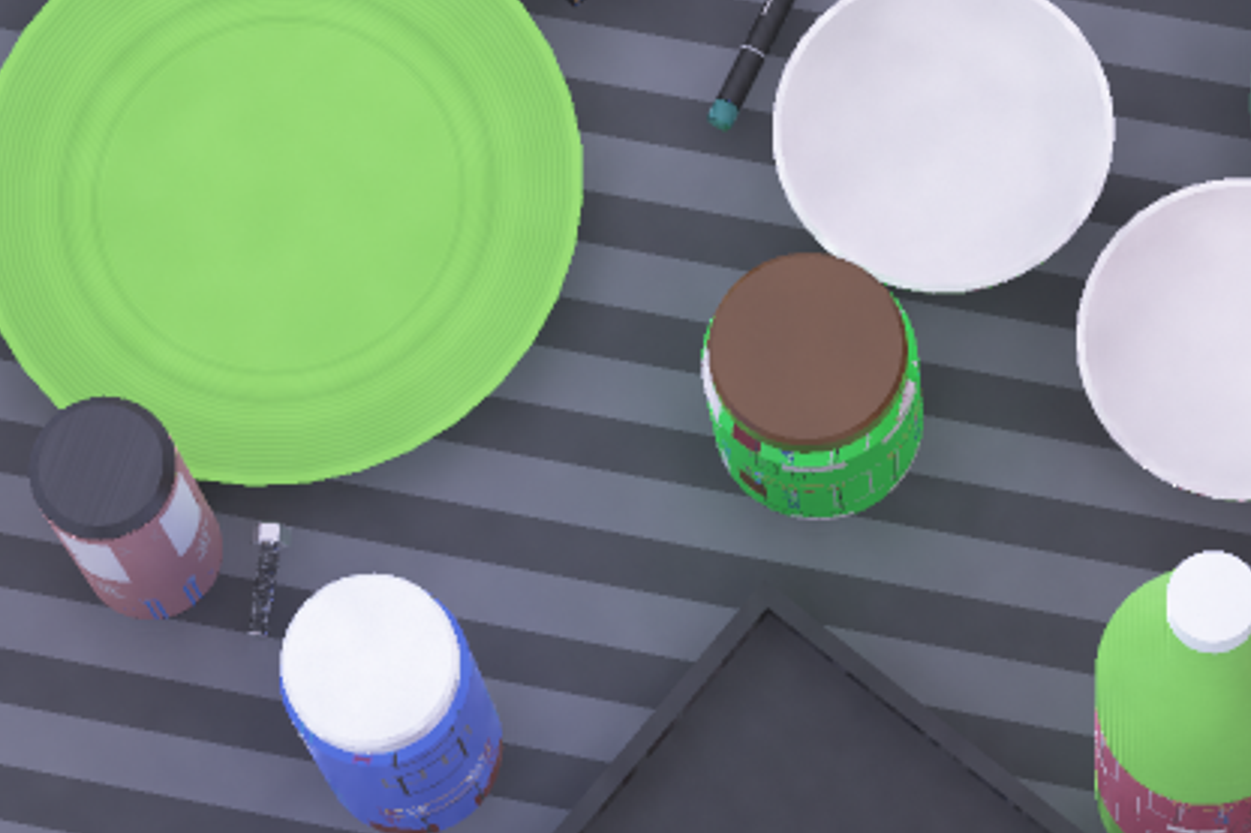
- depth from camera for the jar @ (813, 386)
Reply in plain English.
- Estimated at 2.22 meters.
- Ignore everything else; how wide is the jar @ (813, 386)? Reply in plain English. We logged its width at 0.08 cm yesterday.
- It looks closer to 0.08 meters, so I'd double-check that 0.08 cm.
